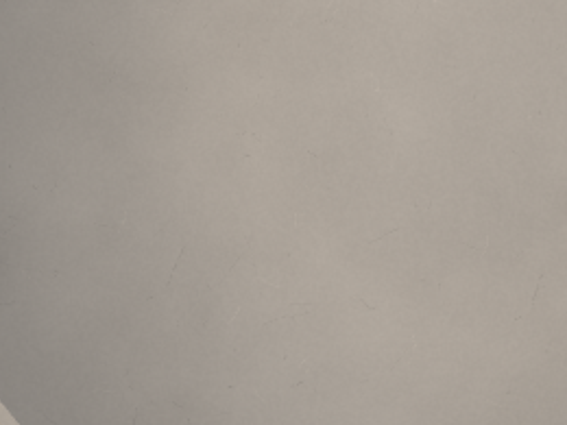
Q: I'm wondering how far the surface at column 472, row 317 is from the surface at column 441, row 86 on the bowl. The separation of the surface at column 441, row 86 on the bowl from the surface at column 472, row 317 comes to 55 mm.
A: 55 mm
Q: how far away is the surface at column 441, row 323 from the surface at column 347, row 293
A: 23 mm
